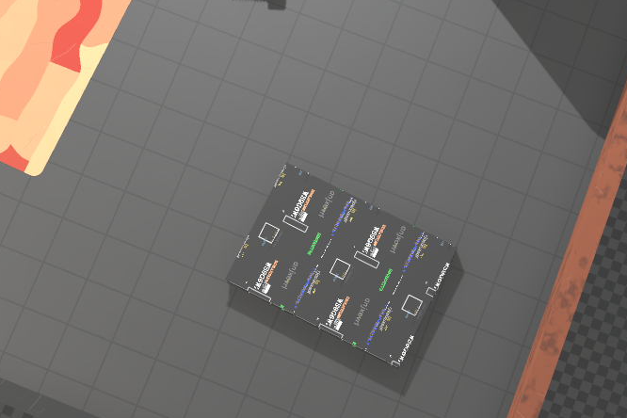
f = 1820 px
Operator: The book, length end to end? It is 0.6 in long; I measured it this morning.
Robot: That 0.6 in doesn't fit this picture. I'd estimate 0.6 feet.
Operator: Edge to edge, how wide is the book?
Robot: 0.4 feet.
